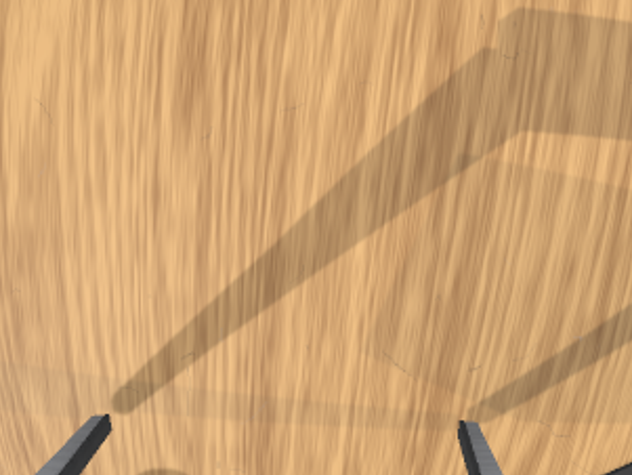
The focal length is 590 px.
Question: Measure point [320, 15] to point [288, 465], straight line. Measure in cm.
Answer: 10.9 cm.

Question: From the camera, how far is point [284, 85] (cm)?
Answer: 12.6 cm.

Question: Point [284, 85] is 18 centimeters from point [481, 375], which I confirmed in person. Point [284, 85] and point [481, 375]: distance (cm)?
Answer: 18 cm.

